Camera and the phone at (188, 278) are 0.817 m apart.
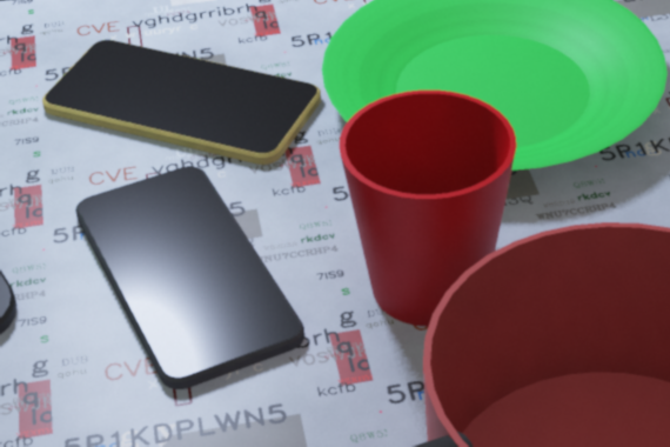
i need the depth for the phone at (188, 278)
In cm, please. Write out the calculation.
Depth = 81.7 cm (as stated)
No estimate is needed, so the answer is 81.7 cm.
